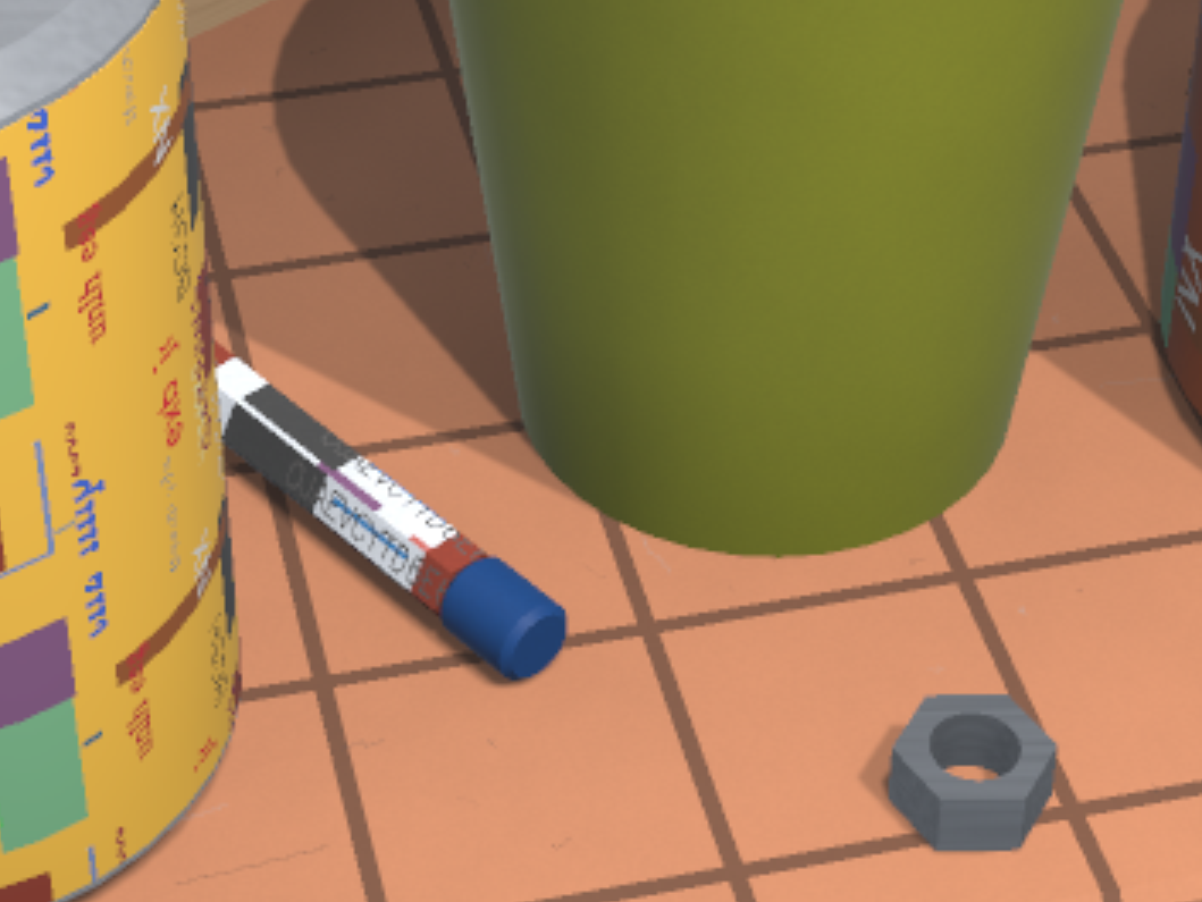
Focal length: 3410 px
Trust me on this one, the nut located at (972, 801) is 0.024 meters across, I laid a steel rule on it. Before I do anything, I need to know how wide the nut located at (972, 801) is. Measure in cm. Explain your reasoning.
Physical span ≈ 2.4 cm (your figure)
Answer: 2.4 cm
